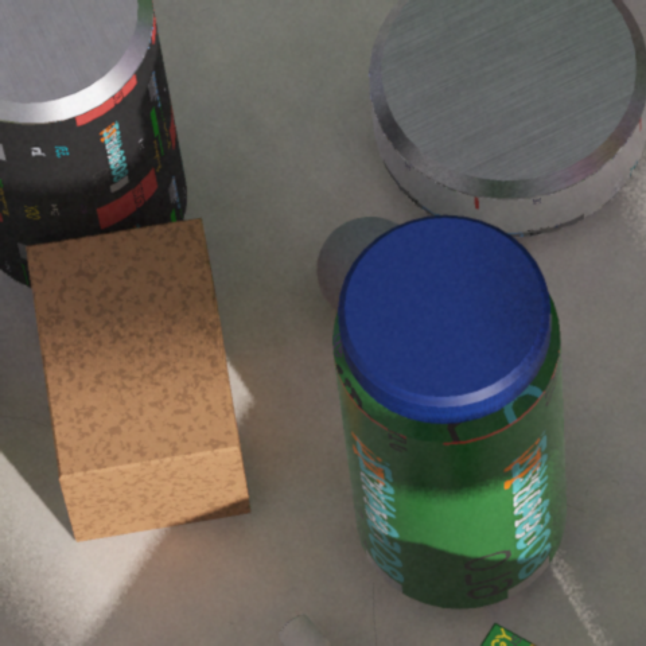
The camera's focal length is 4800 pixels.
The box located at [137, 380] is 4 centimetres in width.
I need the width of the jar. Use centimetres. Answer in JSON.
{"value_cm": 5}

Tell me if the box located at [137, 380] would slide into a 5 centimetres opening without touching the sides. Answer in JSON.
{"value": true}

